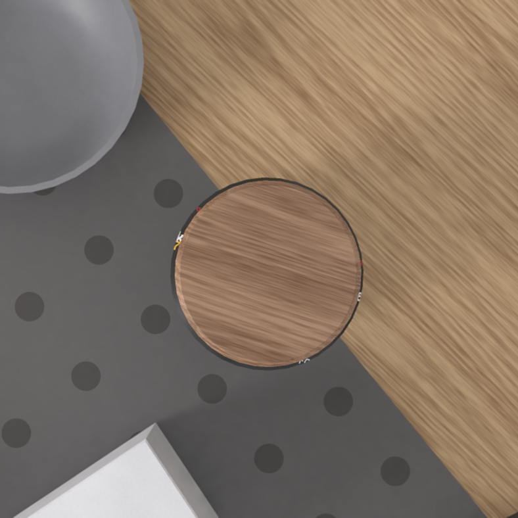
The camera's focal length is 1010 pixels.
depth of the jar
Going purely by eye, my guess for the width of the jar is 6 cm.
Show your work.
True span ≈ 6.9 cm
Edges: (180, 316), (352, 231)
Span in pixels = √((352 - 180)² + (316 - 231)²) = 192 px
Depth = focal length × true span / span in pixels = 1010 × 6.9 / 192 = 36.3 cm
